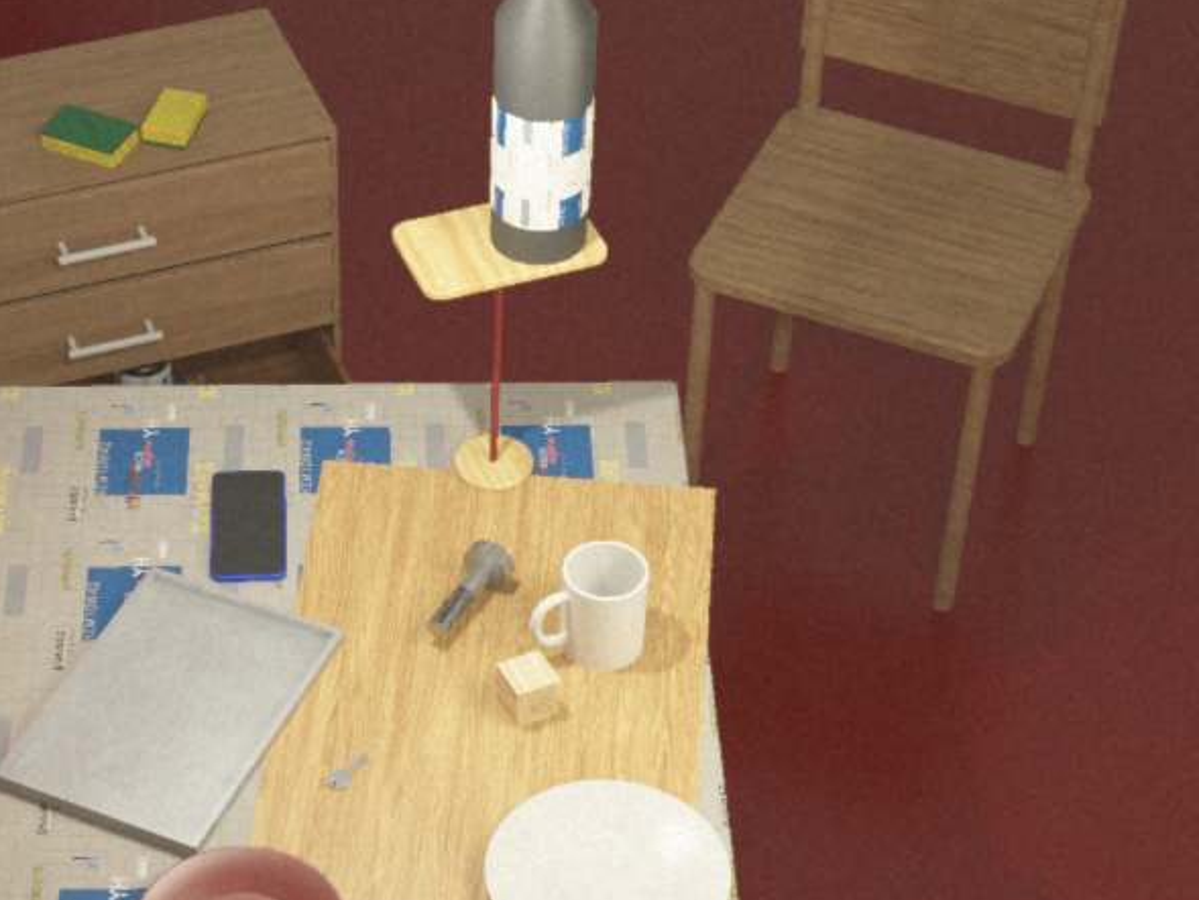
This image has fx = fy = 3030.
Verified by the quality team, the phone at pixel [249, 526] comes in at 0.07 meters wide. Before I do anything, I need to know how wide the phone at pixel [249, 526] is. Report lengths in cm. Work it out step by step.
True span = 7.0 cm (given)
Answer: 7.0 cm
